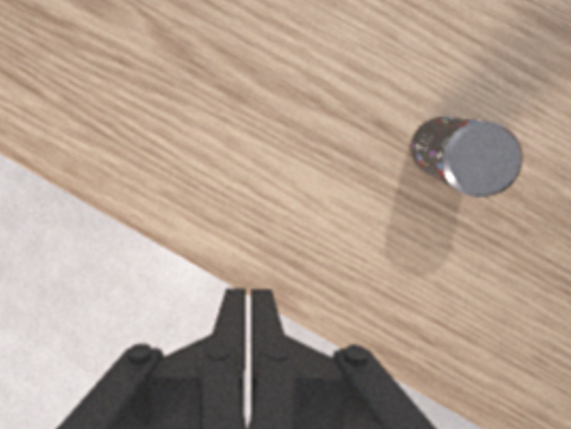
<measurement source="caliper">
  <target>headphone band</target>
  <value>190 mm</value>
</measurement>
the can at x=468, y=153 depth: 399 mm
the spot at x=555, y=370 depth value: 580 mm
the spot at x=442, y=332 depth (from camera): 572 mm
